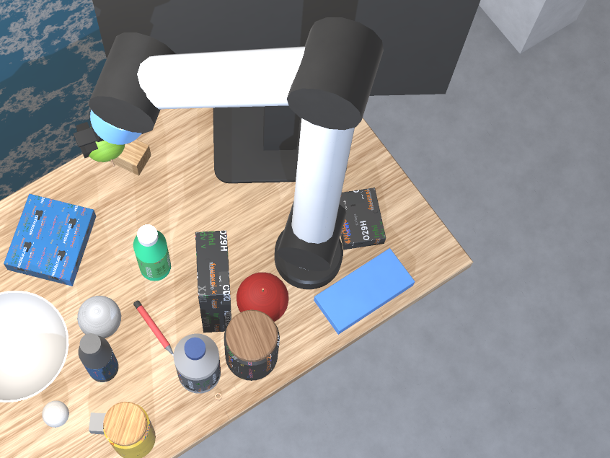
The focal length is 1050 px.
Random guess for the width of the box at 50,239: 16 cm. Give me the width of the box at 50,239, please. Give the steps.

Depth ≈ 165.1 cm
Opposite edges: (16, 228), (83, 250)
Span in the image = √((83 − 16)² + (250 − 228)²) = 71 px
True span = depth × span in the image / focal length = 165.1 × 71 / 1050 = 11.2 cm
